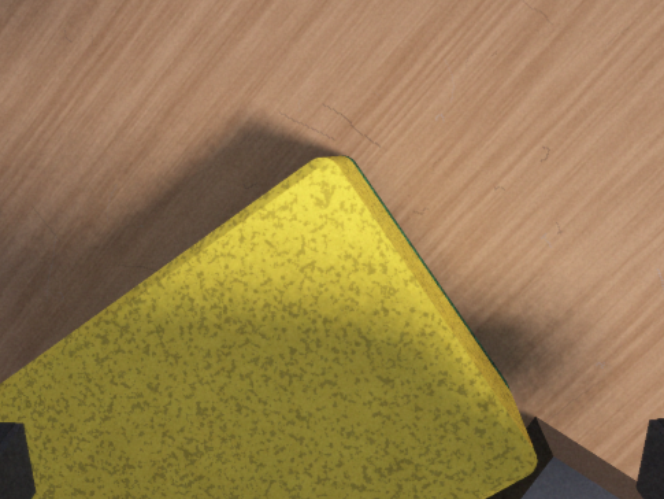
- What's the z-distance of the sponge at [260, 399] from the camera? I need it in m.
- ~0.124 m.
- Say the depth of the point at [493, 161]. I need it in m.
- ~0.15 m.
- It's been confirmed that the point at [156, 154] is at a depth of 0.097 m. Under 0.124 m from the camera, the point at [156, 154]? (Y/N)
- Y.
